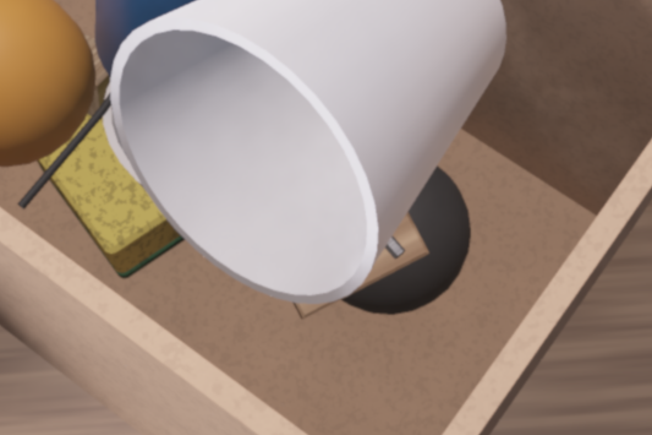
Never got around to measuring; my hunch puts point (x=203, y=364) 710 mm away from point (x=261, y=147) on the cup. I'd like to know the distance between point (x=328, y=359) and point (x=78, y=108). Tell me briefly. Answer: Taking depth into account, point (x=328, y=359) and point (x=78, y=108) are 145 mm apart.
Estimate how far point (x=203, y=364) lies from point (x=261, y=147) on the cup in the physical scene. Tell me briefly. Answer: Straight-line distance, point (x=261, y=147) on the cup to point (x=203, y=364): 107 mm.
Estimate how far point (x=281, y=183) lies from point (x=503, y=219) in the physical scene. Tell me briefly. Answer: The straight-line distance between point (x=503, y=219) and point (x=281, y=183) is 182 mm.
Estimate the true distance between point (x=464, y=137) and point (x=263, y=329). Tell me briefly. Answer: In the real scene, point (x=464, y=137) and point (x=263, y=329) are separated by 127 mm, point to point.
